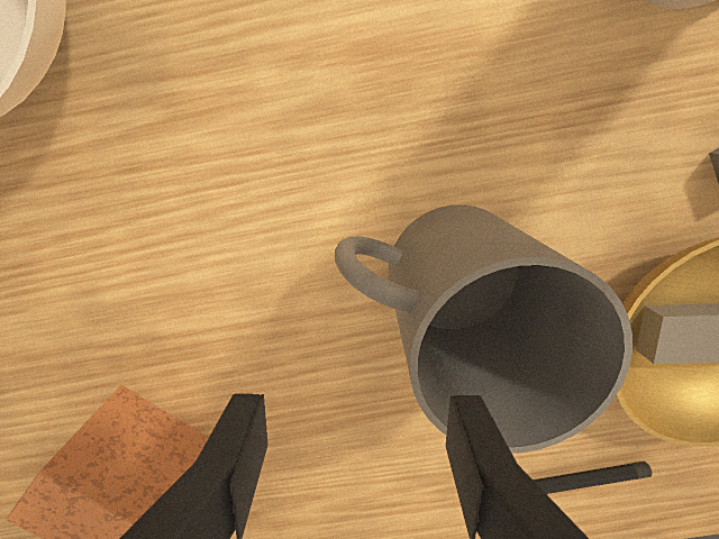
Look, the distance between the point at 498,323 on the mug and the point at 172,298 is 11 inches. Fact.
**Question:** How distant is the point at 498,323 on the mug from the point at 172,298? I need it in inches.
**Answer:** 11 inches

